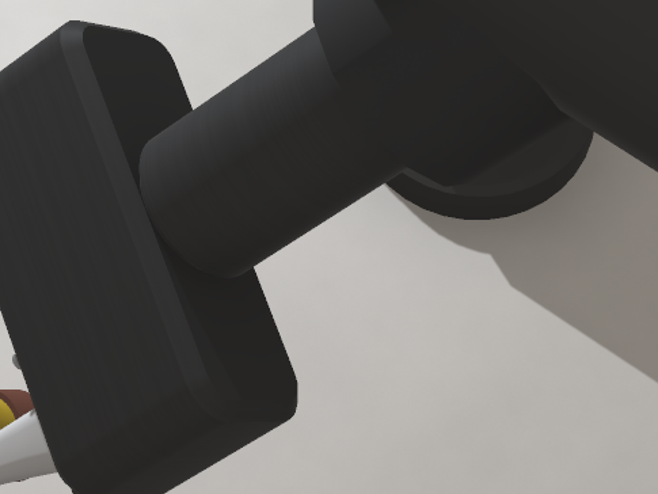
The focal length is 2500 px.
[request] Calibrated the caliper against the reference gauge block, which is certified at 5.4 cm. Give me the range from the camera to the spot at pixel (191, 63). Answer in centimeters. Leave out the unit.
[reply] 122.5
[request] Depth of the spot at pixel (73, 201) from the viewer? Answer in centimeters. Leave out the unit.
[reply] 67.5
